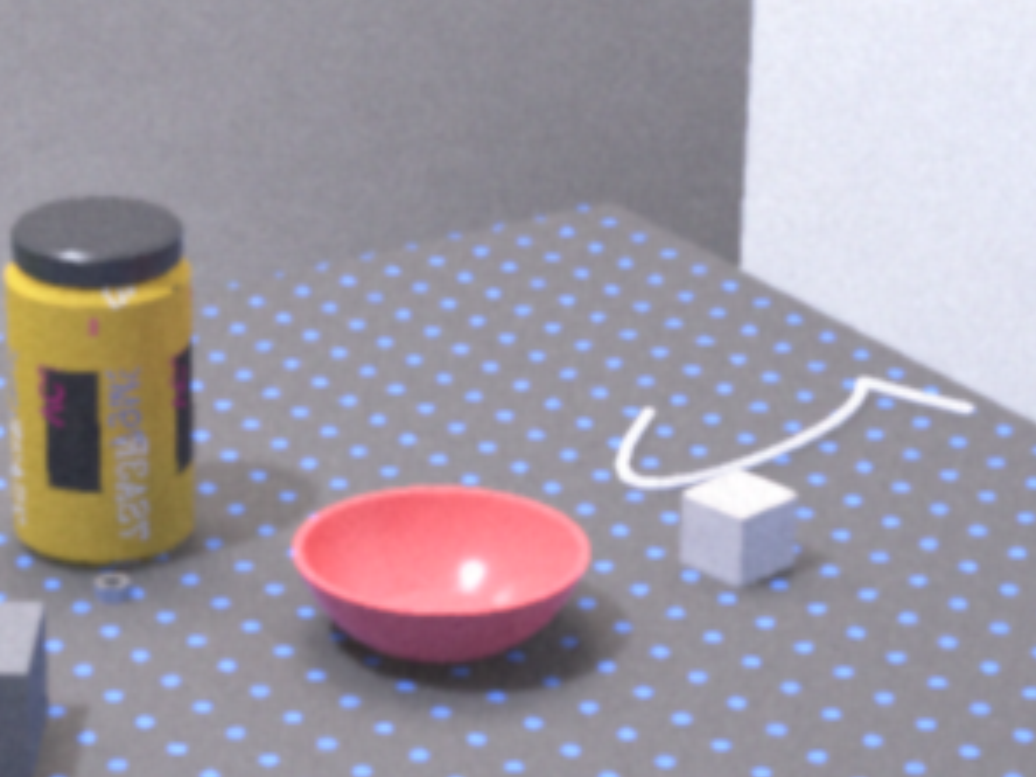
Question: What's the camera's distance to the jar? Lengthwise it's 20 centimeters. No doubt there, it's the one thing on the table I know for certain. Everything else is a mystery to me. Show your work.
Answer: True size = 20.0 cm, as given
Endpoints: (96, 197), (103, 564)
Size in the image = sqrt((103 - 96)**2 + (564 - 197)**2) = 367 px
Focal length ~ 3990 px
Distance from the camera = focal length * true size / size in the image = 3990 * 20.0 / 367 = 217.4 cm
